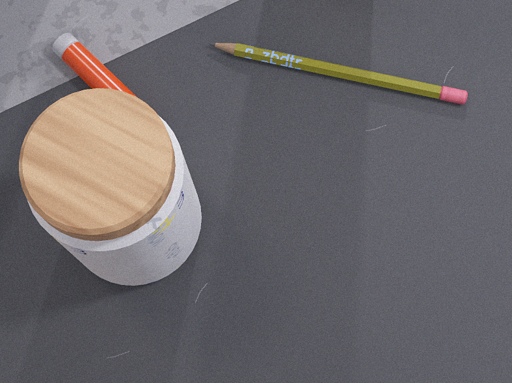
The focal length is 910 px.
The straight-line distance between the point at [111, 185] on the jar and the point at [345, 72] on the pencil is 16.9 cm.
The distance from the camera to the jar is 35.8 cm.
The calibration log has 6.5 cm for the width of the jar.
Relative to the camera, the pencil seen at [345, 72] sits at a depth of 47.9 cm.
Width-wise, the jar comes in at 6.5 cm.
